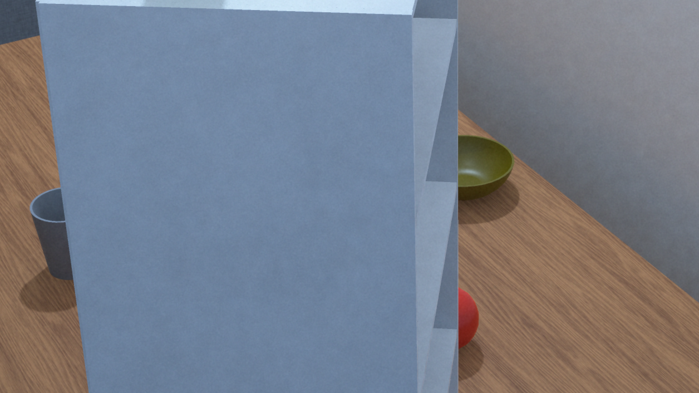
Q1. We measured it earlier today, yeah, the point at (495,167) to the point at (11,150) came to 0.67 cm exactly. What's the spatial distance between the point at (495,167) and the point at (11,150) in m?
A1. That 0.67 cm doesn't fit this picture. I'd estimate 0.67 m.

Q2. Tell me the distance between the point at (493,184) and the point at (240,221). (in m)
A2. Close to 0.99 m.

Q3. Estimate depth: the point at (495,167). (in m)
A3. Depth: 2.32 m.

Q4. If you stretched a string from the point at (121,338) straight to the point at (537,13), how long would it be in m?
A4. Roughly 1.24 m in a straight line.

